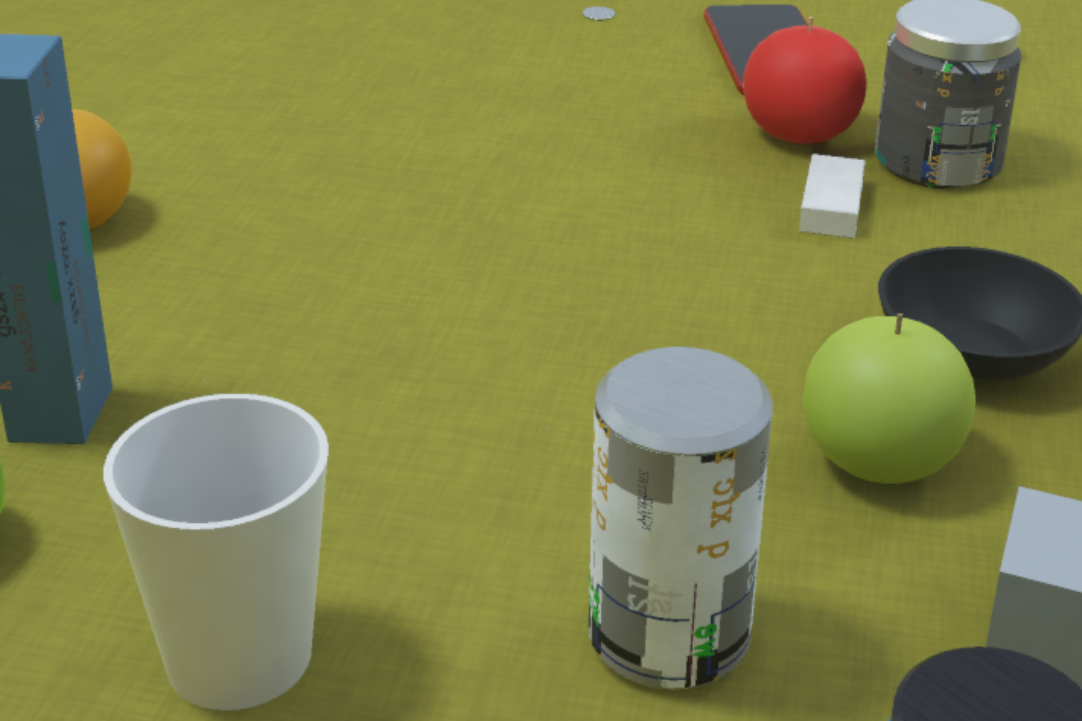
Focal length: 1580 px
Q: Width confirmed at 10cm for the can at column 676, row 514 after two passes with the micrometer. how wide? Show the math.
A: Real size ≈ 10.0 cm (your figure)
No estimate is needed, so the answer is 10.0 cm.
